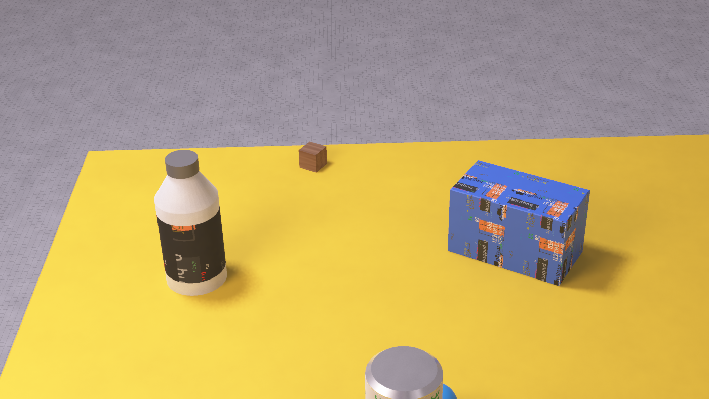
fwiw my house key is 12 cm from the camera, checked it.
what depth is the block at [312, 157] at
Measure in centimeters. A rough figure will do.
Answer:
Approximately 116 cm.
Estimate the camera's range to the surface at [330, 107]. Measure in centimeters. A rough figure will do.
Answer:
Approximately 263 cm.
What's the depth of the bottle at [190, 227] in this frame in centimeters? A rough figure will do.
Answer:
Approximately 94 cm.
